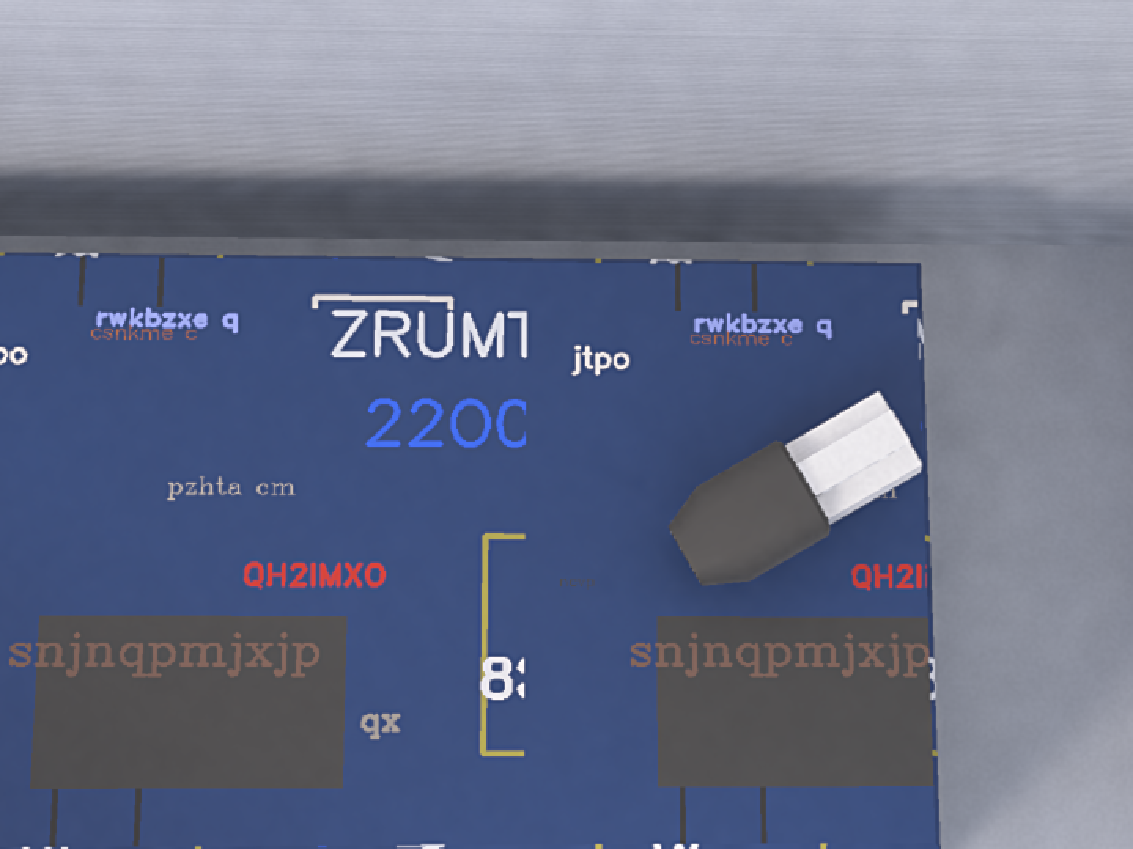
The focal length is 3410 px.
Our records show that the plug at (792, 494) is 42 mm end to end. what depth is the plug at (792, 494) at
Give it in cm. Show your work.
Physical span = 4.2 cm (your figure)
Edges: (685, 555), (902, 430)
Span in the image = √((902 - 685)² + (555 - 430)²) = 250 px
Distance from the camera = focal length · physical span / span in the image = 3410 · 4.2 / 250 = 57.3 cm
